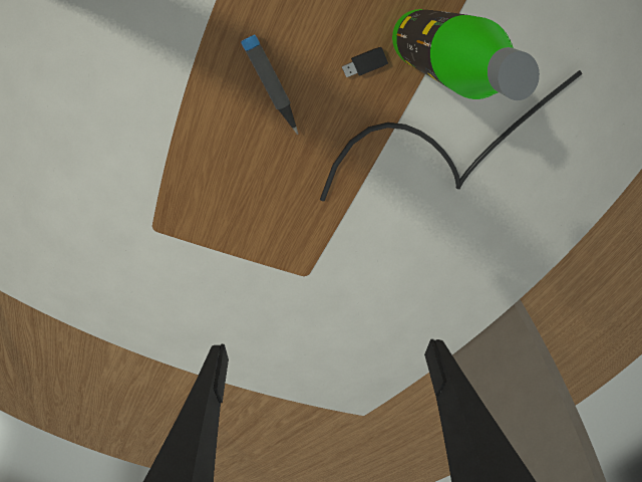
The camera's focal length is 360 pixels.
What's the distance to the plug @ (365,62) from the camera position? I'd say 31.2 centimetres.
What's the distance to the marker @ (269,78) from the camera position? Somewhere near 30.8 centimetres.
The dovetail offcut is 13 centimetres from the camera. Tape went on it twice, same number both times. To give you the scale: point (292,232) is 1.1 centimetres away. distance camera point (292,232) Roughly 43.6 centimetres. The 1.1 centimetres figure must have the wrong number or unit.
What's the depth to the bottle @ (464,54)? 19.2 centimetres or so.
